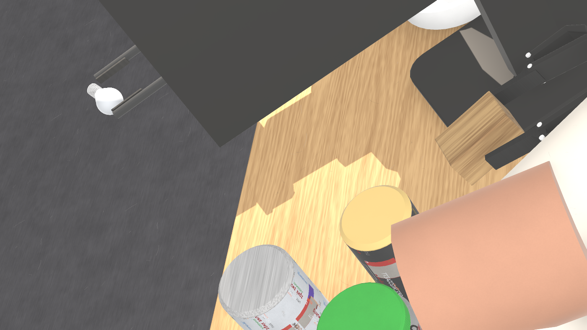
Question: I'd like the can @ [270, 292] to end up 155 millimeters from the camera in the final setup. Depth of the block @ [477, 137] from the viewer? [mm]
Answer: 987 millimeters.

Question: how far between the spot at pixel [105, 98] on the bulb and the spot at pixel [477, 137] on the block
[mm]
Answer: 454 millimeters.

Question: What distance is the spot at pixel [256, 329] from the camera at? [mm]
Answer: 1041 millimeters.

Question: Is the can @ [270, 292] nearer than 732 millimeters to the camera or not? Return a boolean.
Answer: False

